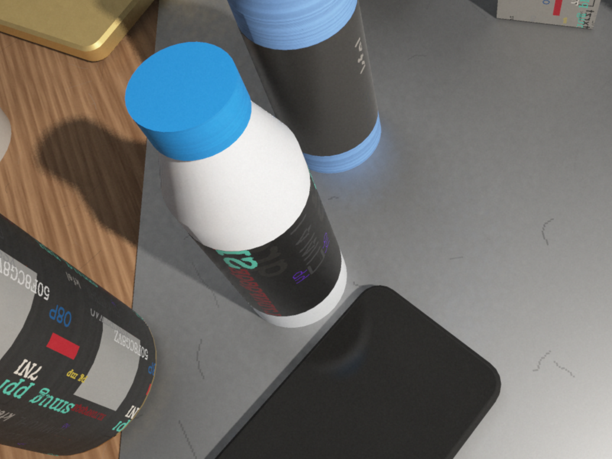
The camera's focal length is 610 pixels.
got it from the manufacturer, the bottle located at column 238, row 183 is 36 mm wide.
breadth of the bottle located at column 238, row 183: 36 mm
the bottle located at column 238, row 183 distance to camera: 142 mm
